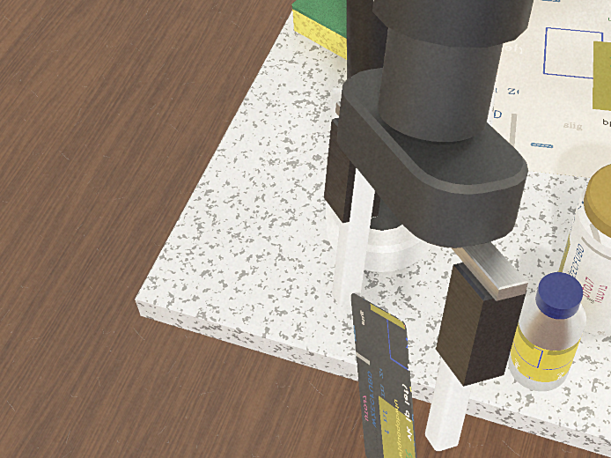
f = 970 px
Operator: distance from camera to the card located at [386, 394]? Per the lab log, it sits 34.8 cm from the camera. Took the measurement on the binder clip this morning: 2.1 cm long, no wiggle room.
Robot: 34.8 cm
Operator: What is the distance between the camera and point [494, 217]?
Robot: 26.4 cm
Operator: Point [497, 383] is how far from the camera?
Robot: 57.5 cm
